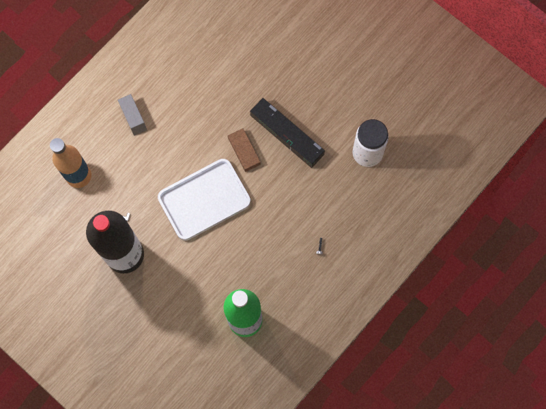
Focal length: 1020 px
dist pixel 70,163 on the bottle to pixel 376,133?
0.66 meters

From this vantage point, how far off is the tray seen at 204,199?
2.34 meters

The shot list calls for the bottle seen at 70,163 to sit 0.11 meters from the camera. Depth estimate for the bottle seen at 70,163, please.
2.2 meters

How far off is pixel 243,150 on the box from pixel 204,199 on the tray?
0.14 meters

